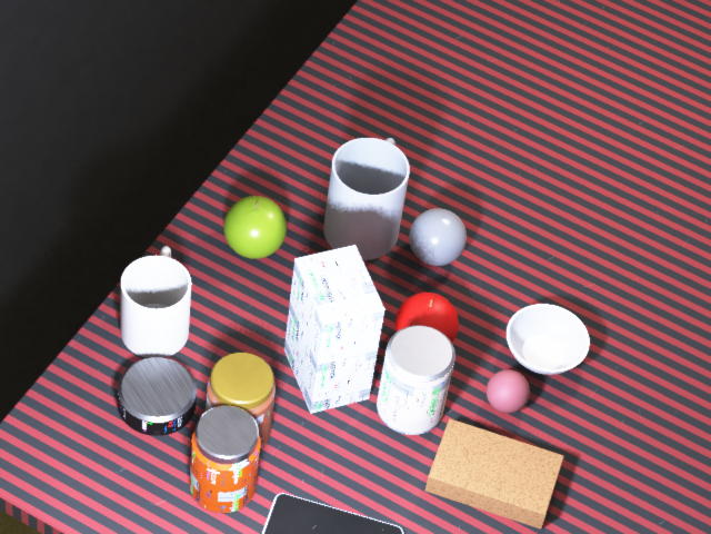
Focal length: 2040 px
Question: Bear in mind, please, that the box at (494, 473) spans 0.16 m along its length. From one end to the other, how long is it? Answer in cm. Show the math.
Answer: True size = 16.0 cm, as given
No estimate is needed, so the answer is 16.0 cm.
